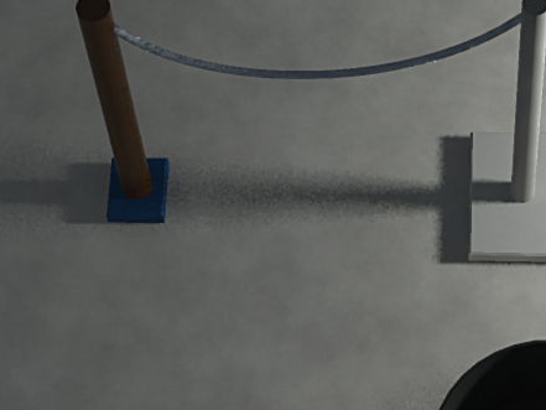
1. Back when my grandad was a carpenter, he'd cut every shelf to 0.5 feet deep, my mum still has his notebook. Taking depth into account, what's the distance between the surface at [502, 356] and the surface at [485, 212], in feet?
0.7 feet.
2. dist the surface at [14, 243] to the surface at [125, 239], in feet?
0.3 feet.
